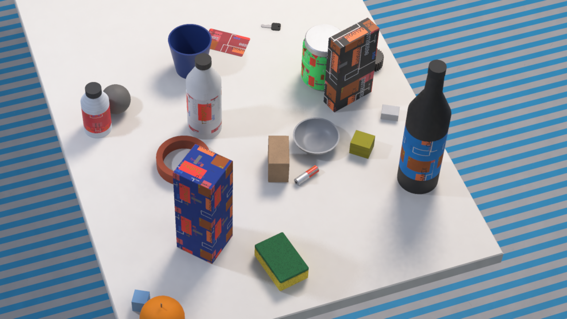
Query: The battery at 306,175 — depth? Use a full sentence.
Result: The battery at 306,175 sits 7.8 feet from the camera.
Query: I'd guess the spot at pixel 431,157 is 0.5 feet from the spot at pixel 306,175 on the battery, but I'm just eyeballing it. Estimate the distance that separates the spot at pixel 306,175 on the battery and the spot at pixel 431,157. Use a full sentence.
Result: Taking depth into account, the spot at pixel 306,175 on the battery and the spot at pixel 431,157 are 0.8 feet apart.
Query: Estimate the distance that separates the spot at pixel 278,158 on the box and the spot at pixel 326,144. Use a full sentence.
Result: Between the spot at pixel 278,158 on the box and the spot at pixel 326,144, the distance is 0.4 feet.
